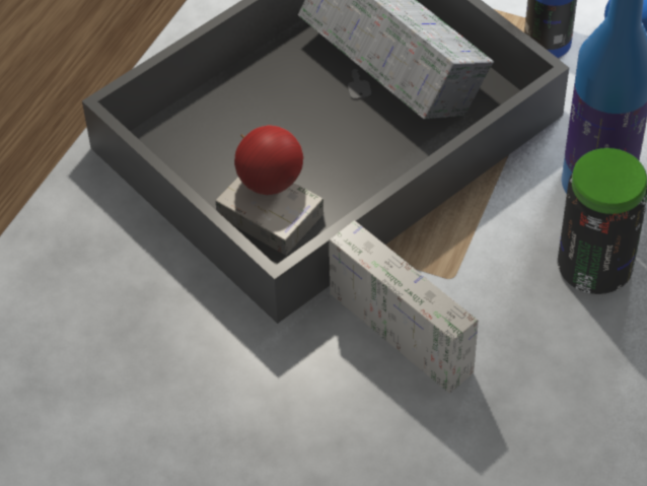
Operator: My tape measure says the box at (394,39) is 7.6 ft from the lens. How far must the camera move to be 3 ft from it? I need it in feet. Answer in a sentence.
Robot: That would be 4.6 ft.
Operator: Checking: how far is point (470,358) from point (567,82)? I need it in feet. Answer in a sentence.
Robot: It comes to 1.4 ft.
